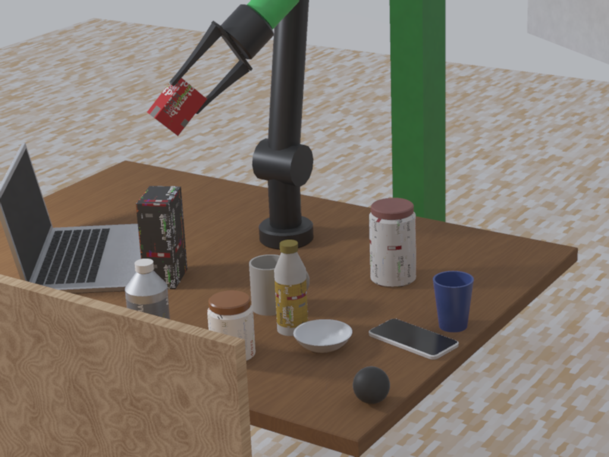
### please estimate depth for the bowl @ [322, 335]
227 cm

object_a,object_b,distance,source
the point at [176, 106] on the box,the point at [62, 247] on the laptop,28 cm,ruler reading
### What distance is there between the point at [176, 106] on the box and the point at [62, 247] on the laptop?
28 cm

